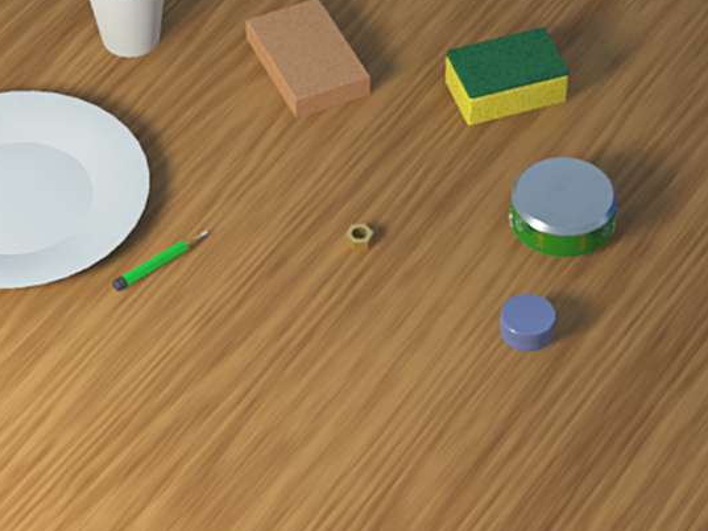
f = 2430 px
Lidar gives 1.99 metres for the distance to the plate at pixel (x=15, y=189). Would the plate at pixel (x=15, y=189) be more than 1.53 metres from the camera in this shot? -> yes
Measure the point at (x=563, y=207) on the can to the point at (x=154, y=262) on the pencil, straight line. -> approximately 0.33 metres
